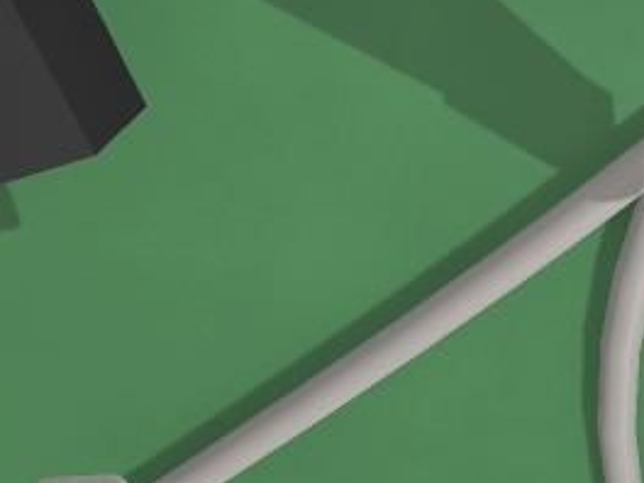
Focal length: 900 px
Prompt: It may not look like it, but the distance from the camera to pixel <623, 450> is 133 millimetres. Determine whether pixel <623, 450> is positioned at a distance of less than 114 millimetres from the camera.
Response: No.

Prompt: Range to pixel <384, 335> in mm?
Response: 132 millimetres.

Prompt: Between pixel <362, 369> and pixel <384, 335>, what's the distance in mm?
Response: 6 millimetres.

